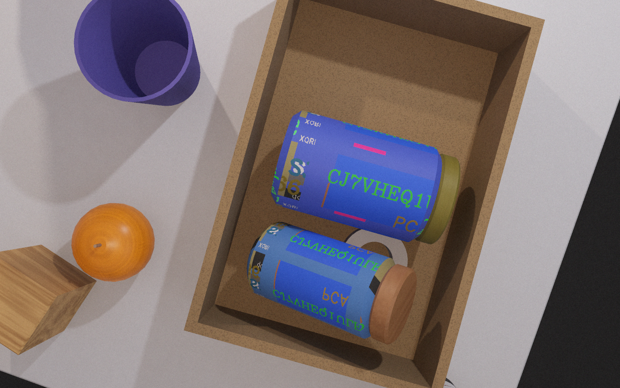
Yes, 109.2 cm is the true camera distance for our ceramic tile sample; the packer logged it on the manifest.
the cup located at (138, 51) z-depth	47.5 cm
